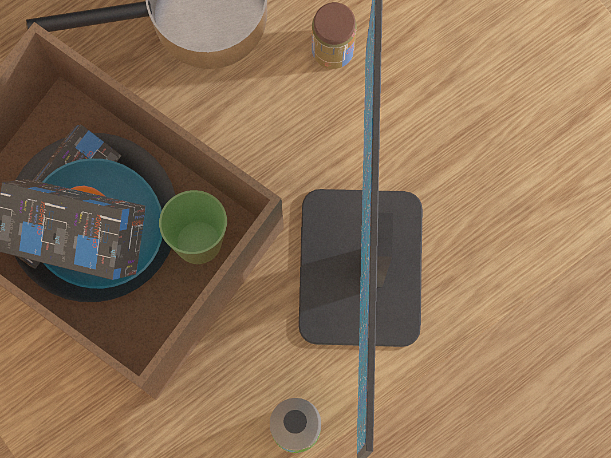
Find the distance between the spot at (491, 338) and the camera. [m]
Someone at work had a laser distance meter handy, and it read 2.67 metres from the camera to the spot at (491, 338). 2.67 metres
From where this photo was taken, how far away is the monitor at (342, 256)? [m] 2.07 metres
